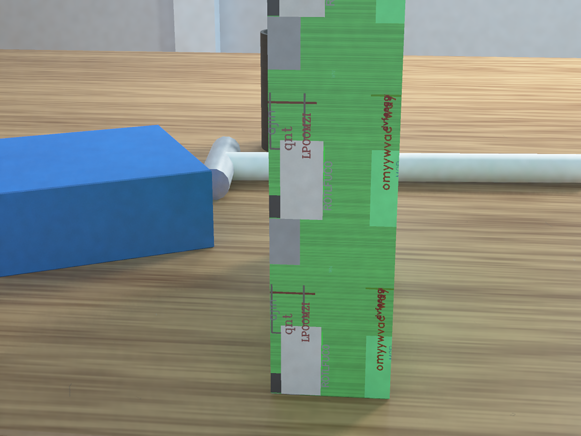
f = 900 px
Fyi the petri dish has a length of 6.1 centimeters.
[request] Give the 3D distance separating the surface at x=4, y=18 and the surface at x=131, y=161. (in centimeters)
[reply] 307.1
